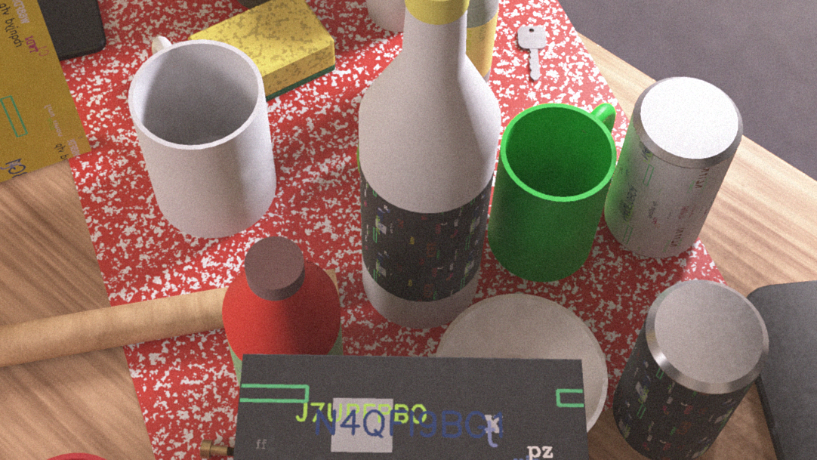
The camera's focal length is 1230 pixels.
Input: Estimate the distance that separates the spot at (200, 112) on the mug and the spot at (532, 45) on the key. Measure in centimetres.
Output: about 25.1 cm
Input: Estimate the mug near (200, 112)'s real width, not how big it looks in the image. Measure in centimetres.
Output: about 7.8 cm
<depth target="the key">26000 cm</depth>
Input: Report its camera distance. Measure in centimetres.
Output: That 26000 cm doesn't fit this picture. I'd estimate 91 cm.
